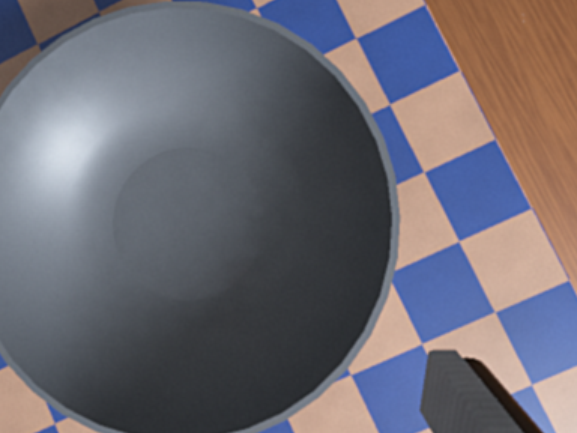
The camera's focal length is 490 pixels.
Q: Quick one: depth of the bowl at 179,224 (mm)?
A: 235 mm
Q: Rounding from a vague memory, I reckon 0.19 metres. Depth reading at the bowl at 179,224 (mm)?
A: 235 mm
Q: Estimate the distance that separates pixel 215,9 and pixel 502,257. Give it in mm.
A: 173 mm
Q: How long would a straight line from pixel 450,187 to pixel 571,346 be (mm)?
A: 91 mm
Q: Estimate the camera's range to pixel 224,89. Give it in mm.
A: 226 mm
